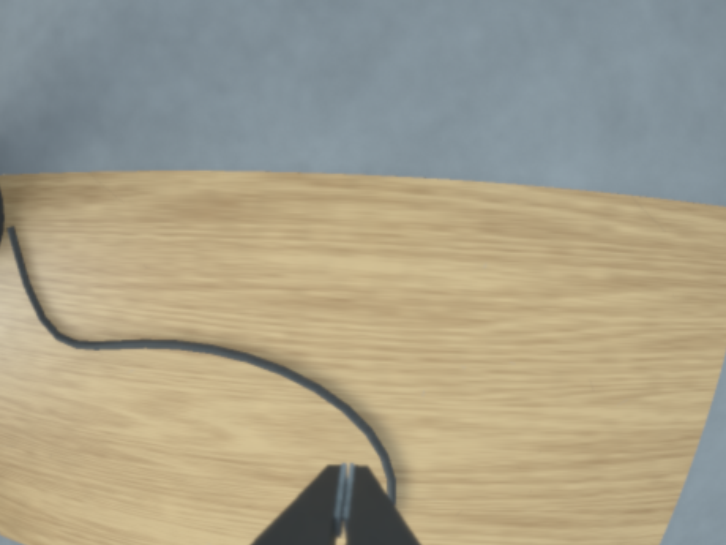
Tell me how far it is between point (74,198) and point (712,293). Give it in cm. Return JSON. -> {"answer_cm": 42.1}
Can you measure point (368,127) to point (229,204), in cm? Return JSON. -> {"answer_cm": 9.2}
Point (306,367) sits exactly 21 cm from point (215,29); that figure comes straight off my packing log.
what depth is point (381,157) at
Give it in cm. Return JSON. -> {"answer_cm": 27.7}
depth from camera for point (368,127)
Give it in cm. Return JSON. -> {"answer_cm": 27.4}
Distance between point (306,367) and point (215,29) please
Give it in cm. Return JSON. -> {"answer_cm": 21}
